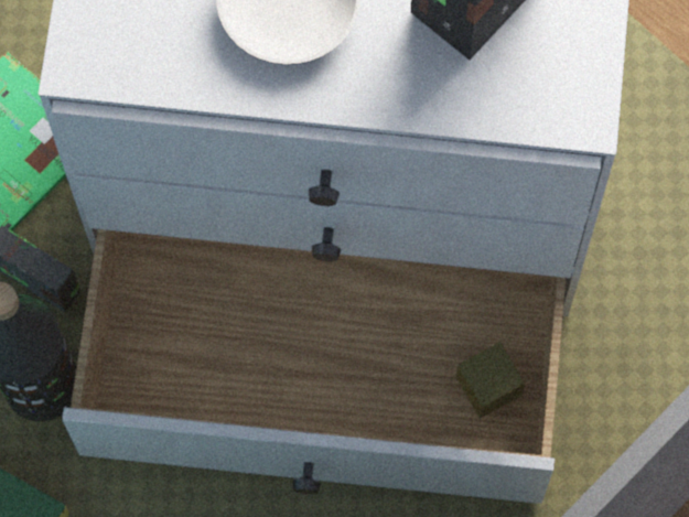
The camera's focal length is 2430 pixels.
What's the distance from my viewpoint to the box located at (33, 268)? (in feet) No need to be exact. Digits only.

8

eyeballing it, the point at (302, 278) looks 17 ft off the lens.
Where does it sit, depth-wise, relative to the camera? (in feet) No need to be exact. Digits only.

8

